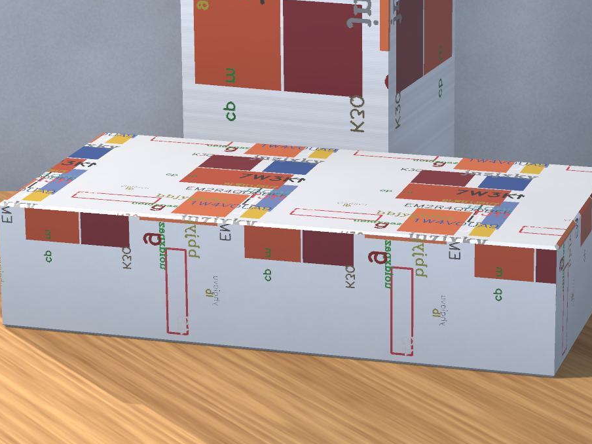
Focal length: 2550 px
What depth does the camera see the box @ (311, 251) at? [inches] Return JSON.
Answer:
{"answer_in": 27.6}
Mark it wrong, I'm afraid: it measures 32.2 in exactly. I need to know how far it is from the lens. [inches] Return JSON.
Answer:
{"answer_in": 32.2}
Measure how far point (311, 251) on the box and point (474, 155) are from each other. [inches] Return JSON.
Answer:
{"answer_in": 8.1}
